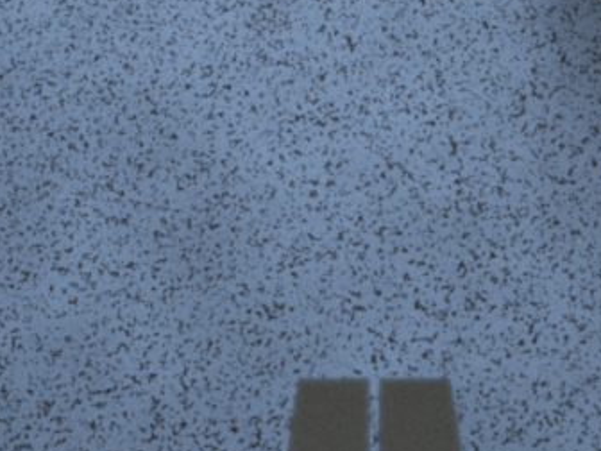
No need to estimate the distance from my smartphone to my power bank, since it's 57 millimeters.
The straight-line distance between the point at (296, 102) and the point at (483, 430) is 170 millimeters.
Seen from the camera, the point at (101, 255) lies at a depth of 342 millimeters.
